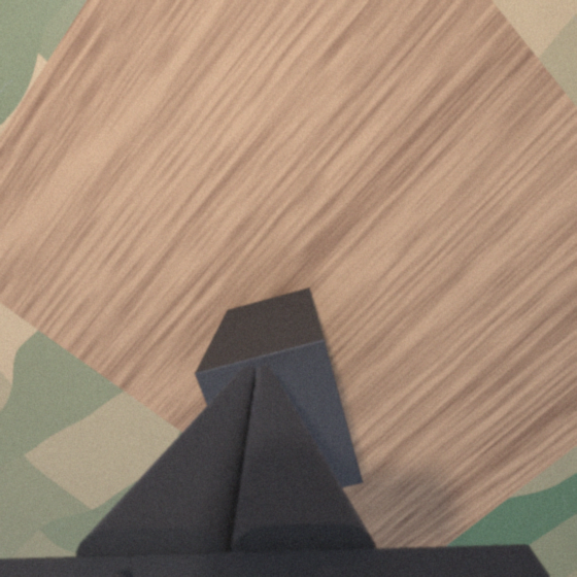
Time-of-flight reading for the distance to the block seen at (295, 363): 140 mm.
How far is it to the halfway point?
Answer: 70 mm
